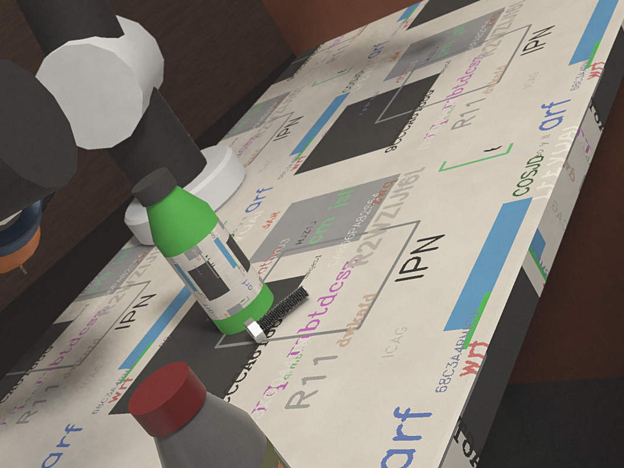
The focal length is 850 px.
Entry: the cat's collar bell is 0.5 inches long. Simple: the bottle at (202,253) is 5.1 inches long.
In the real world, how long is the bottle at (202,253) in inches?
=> 5.1 inches
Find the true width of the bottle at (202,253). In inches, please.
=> about 1.9 inches
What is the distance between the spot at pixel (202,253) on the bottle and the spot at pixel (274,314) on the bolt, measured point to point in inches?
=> about 2.6 inches
